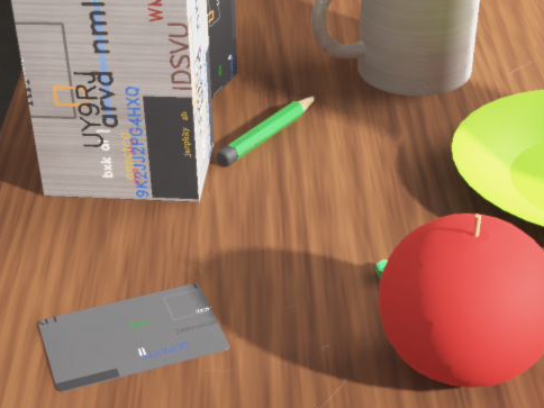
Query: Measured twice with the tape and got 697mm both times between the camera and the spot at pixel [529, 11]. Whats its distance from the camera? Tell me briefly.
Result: The camera is 697mm from the spot at pixel [529, 11].
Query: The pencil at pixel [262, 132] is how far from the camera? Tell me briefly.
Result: It's 563mm away.
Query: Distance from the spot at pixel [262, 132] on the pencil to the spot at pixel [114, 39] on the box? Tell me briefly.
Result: 117mm
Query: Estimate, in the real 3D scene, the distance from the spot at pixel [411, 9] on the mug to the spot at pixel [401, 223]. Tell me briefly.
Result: It comes to 137mm.
